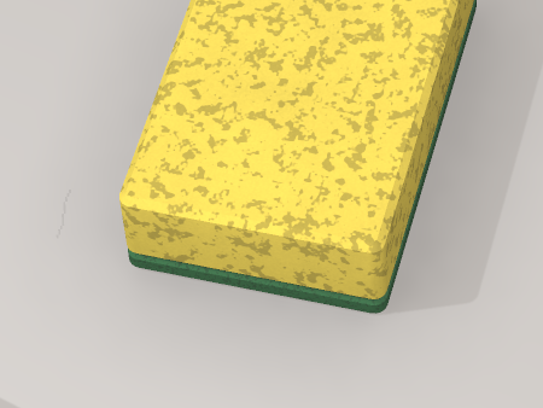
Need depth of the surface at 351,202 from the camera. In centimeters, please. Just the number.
85.5
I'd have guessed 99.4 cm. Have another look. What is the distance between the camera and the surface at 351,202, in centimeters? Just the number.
85.5
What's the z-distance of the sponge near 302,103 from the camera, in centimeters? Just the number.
87.5
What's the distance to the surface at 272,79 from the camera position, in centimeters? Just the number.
88
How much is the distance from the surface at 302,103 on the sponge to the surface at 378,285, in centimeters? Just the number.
5.5
